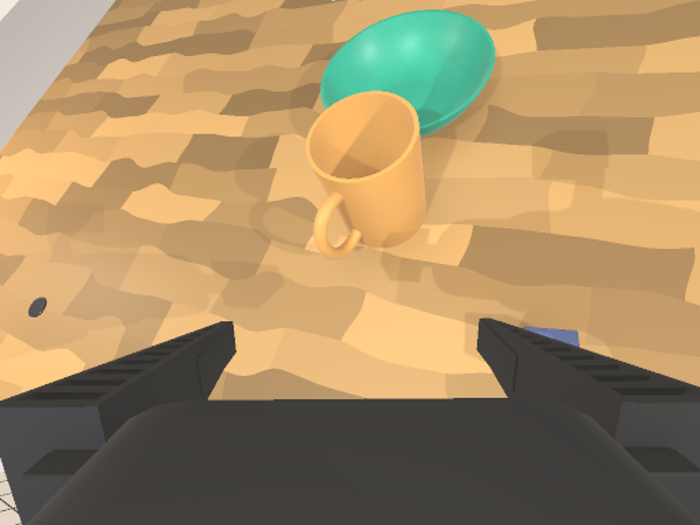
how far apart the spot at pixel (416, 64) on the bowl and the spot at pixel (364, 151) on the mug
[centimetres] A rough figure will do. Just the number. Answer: 15
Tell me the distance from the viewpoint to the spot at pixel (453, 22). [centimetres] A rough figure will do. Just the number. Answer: 31
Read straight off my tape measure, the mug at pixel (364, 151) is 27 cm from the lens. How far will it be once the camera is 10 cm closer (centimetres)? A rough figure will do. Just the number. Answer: 17
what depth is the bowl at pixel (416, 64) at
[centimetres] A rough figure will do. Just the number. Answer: 34
